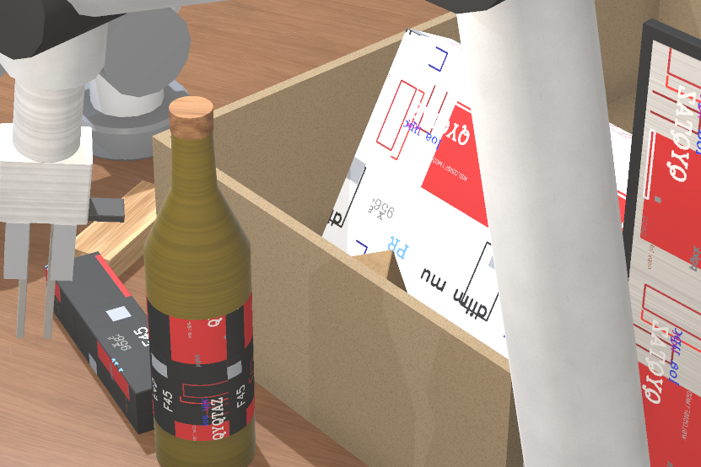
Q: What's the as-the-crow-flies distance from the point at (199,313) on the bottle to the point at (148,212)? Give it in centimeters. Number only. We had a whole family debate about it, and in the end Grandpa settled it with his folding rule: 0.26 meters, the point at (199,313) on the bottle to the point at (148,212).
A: 26
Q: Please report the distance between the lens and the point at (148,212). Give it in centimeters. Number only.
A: 128.7
